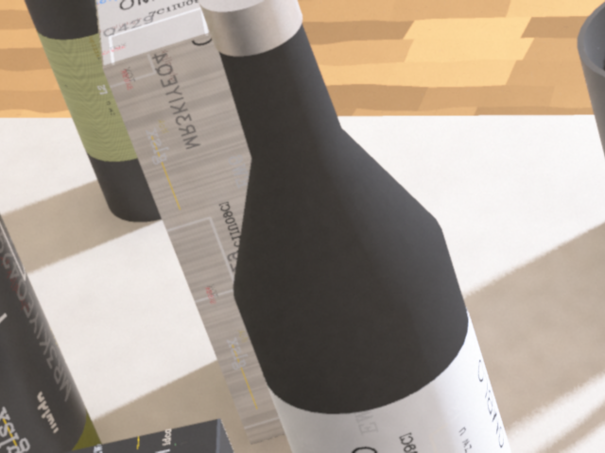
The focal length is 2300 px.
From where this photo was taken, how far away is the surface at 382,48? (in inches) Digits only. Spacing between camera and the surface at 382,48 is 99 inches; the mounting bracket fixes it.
99

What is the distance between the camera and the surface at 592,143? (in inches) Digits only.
45

